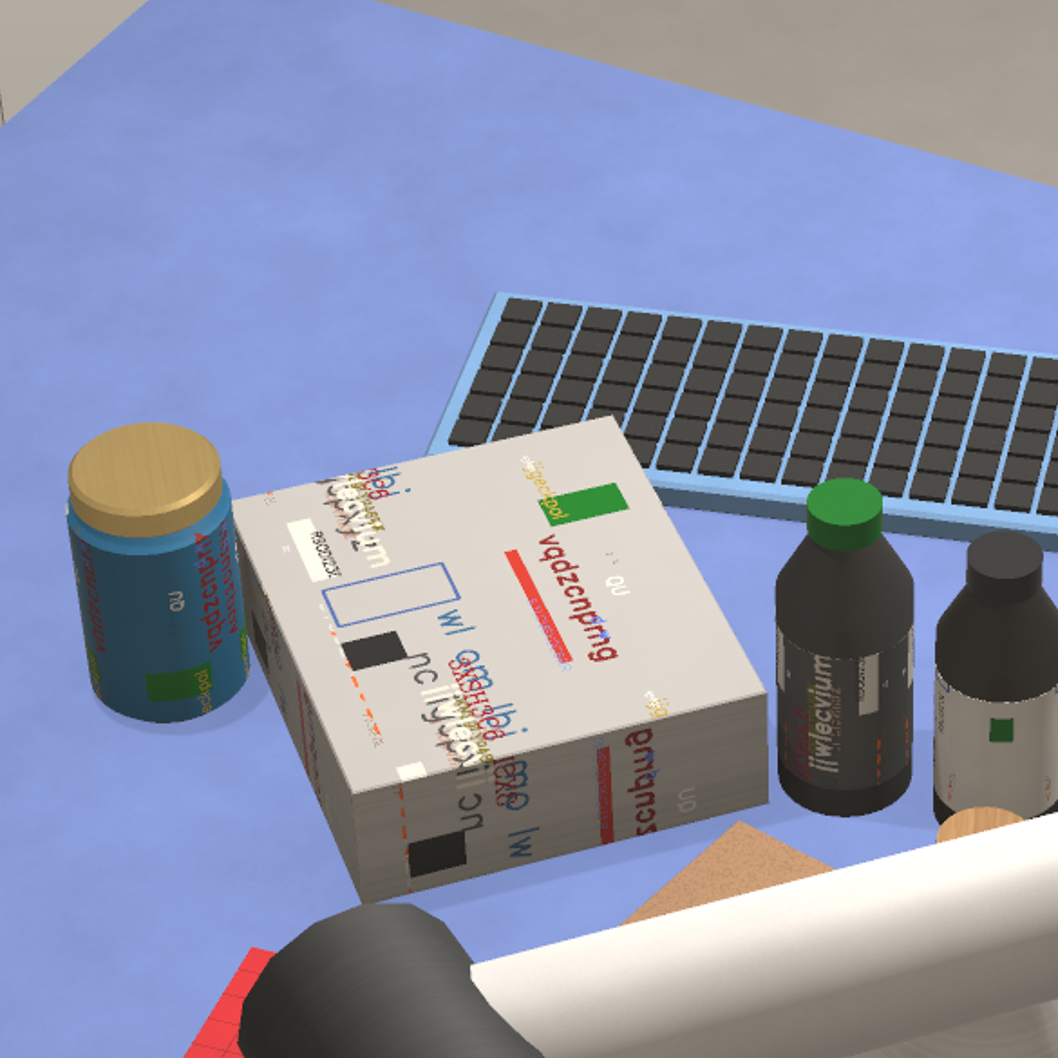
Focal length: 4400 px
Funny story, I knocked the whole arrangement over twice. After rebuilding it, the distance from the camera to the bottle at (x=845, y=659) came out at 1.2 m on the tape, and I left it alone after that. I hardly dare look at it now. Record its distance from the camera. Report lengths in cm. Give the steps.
Depth ≈ 120.0 cm (from the question)
There's nothing to calculate: the depth is 120.0 cm.
